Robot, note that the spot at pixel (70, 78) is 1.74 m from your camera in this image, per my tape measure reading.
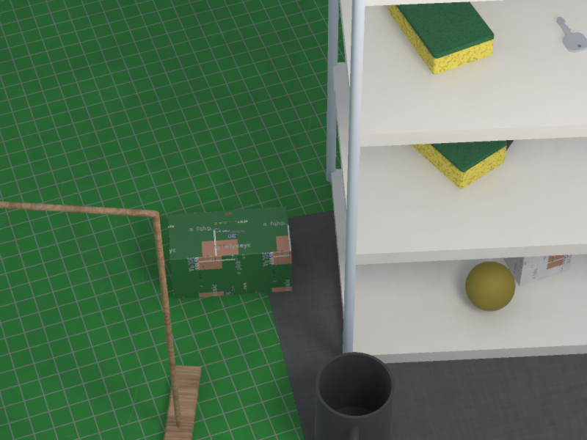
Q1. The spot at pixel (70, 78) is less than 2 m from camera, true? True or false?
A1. True.

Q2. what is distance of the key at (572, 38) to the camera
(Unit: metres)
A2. 1.34 m.

